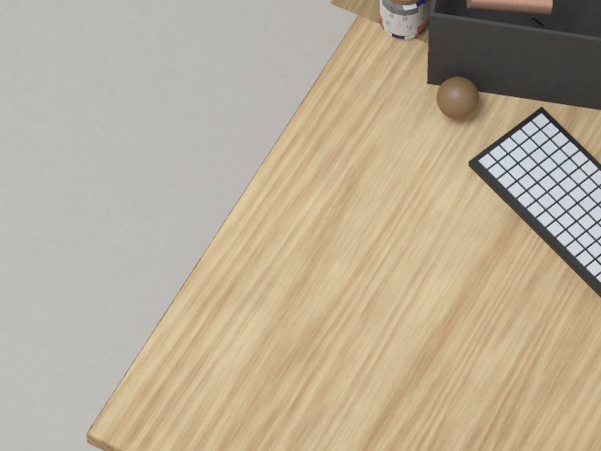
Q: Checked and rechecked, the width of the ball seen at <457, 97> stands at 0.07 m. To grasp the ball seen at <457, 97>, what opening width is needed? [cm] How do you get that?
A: Real size ≈ 7.0 cm (your figure)
Answer: 7.0 cm
